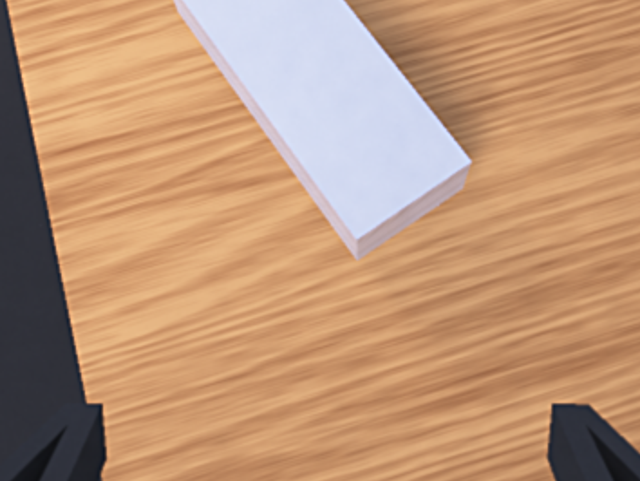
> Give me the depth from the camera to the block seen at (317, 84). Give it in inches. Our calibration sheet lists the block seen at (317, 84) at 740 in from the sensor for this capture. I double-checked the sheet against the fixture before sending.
It looks closer to 13.6 in, so I'd double-check that 740 in.
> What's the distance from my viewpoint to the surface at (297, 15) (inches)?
About 13.9 in.
